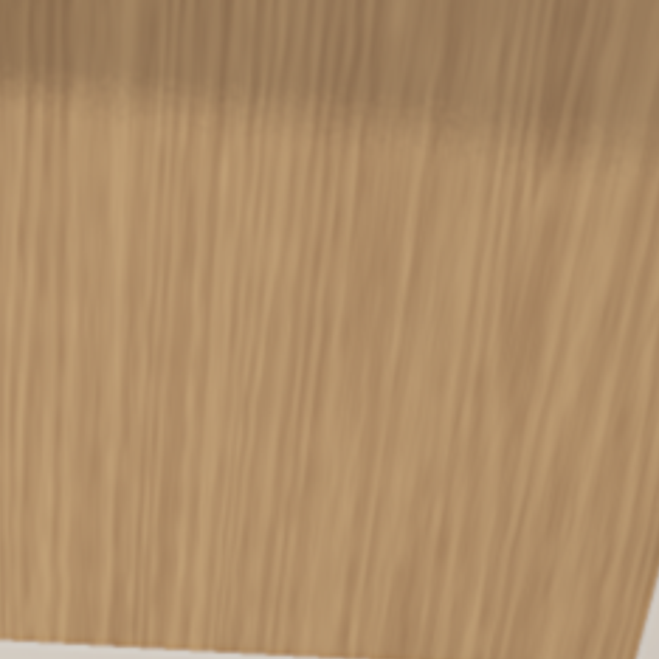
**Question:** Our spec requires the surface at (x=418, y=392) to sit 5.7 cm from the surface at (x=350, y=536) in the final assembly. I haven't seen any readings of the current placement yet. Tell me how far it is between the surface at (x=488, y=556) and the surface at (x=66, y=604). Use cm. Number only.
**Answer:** 10.1

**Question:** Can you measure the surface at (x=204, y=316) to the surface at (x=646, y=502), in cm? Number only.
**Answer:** 11.1

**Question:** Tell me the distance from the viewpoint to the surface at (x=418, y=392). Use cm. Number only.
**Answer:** 20.1

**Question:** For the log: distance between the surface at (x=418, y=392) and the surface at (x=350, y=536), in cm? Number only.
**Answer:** 3.8

